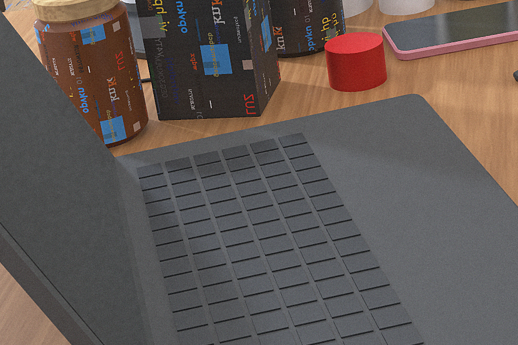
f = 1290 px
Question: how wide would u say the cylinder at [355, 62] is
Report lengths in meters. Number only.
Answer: 0.041

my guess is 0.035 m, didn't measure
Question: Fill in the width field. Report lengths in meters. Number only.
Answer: 0.041

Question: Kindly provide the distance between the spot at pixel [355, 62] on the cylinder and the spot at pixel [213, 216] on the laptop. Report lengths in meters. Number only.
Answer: 0.212

